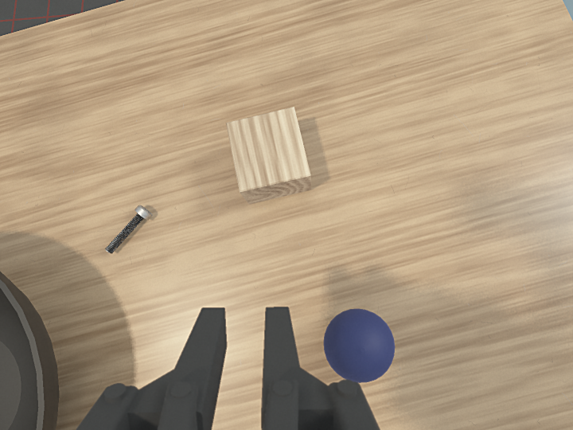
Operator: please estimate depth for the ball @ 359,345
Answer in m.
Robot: 0.194 m from the camera.
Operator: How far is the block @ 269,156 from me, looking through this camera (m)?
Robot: 0.224 m from the camera.
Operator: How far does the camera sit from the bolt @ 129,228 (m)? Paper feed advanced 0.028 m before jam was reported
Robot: 0.249 m or so.
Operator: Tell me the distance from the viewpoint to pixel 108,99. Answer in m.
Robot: Roughly 0.278 m from the viewpoint.
